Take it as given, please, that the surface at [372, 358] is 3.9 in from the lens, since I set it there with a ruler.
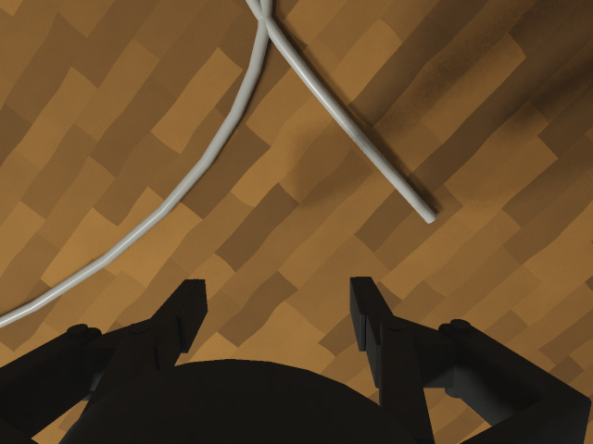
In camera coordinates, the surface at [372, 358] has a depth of 3.9 in.
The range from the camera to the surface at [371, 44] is 6.8 in.
